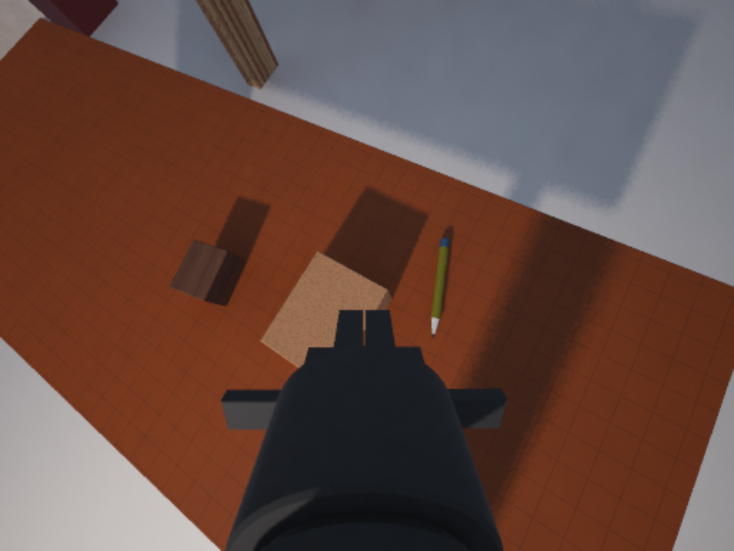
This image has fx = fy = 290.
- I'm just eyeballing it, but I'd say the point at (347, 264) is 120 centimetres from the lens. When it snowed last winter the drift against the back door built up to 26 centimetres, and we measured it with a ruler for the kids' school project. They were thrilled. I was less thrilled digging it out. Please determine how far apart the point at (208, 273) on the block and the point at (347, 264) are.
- About 18.3 centimetres.
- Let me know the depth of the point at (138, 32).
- About 194.5 centimetres.
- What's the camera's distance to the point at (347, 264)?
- About 40.2 centimetres.
